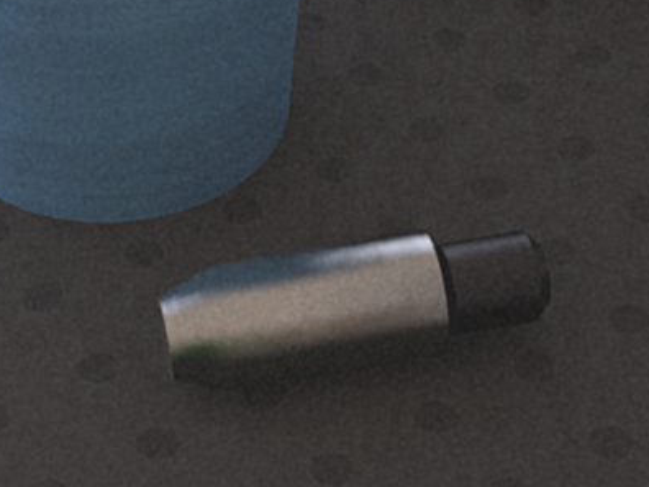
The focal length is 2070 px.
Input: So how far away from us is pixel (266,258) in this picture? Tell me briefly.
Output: 0.248 metres or so.
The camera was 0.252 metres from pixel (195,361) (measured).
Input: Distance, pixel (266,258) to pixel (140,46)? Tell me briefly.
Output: 0.031 metres
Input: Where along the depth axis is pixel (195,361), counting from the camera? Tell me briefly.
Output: The depth is 0.252 metres.
